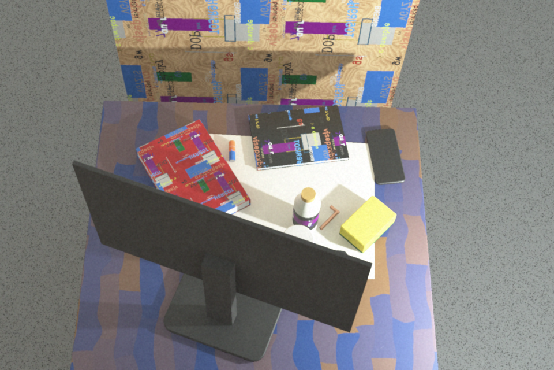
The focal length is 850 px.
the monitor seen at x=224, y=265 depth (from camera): 150 cm
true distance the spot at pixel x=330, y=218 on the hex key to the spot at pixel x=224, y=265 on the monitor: 42 cm
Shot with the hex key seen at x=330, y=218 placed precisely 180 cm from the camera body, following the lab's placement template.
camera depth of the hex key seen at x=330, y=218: 180 cm
